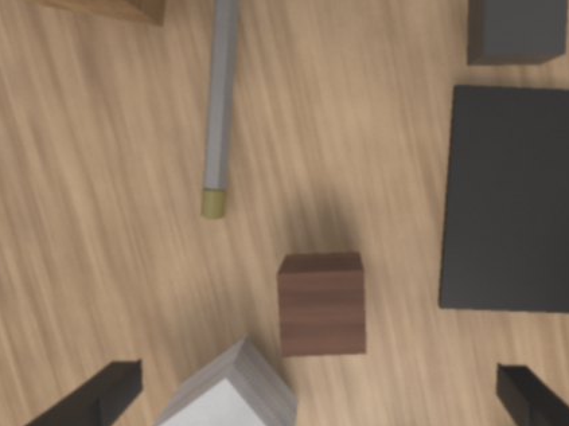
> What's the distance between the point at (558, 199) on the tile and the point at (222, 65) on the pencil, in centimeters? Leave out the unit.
15
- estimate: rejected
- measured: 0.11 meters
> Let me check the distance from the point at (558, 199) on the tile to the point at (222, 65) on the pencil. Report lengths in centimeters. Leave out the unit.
11
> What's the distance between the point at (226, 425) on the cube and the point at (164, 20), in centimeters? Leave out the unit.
11.9
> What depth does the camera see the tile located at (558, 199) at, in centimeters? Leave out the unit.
13.3
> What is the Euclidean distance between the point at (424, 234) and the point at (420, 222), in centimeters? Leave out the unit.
0.4
